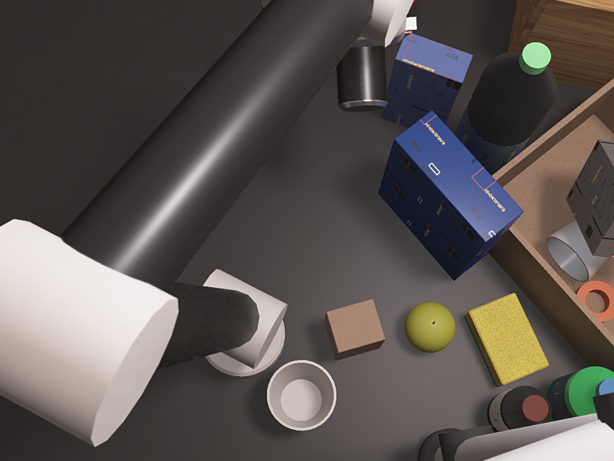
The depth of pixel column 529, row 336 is 1.13 metres.
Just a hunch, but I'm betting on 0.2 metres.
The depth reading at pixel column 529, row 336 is 1.13 metres.
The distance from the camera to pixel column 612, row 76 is 1.22 metres.
